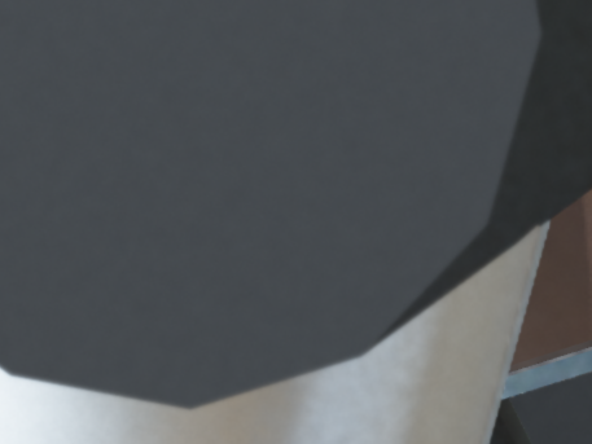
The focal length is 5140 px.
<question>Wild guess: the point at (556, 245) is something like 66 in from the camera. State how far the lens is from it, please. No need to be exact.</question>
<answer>about 41 in</answer>
